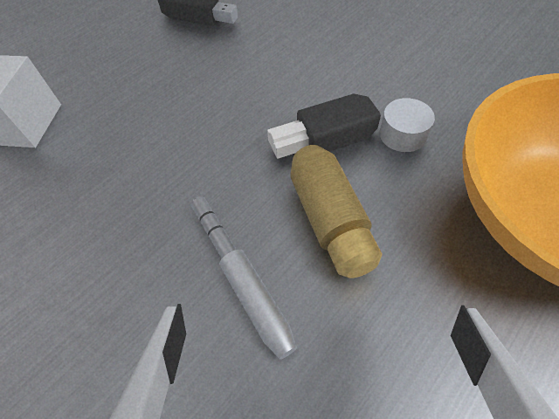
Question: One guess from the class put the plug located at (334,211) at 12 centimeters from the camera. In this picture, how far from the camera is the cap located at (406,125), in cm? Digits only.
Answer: 15.9

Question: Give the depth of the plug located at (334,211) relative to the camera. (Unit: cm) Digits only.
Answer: 13

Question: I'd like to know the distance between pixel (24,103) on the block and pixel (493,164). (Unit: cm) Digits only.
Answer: 20.2

